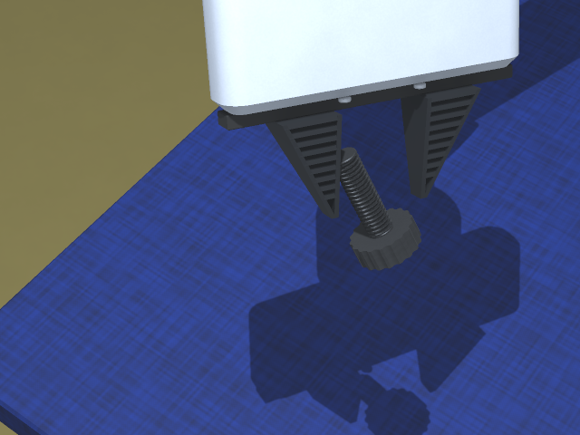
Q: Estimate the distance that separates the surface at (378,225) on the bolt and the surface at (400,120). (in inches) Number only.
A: 12.2
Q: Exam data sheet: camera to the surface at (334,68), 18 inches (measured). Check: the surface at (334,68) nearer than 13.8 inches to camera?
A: no
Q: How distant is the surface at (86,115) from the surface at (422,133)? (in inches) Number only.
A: 59.4
